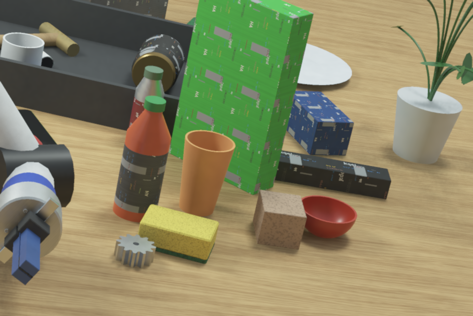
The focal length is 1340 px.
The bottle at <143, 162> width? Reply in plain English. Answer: Somewhere near 0.2 feet.
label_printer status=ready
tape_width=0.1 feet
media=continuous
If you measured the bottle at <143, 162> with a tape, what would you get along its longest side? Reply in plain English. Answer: Around 0.6 feet, longest side.
